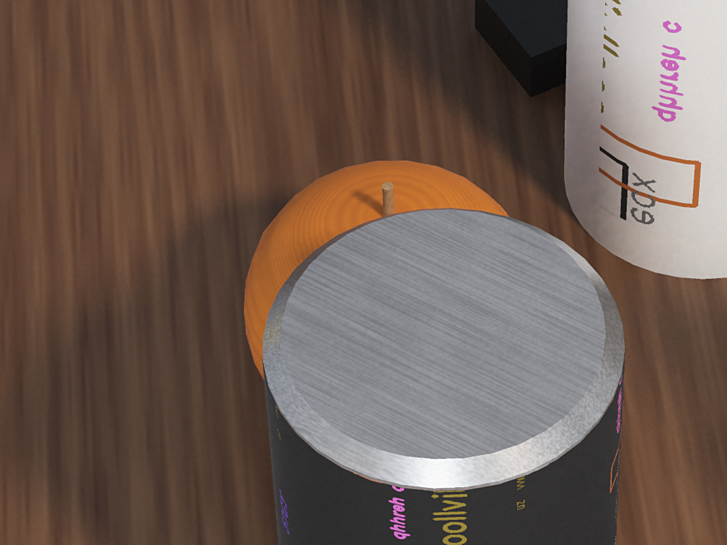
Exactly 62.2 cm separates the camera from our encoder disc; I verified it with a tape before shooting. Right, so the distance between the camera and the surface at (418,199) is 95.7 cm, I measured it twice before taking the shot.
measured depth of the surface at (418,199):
95.7 cm
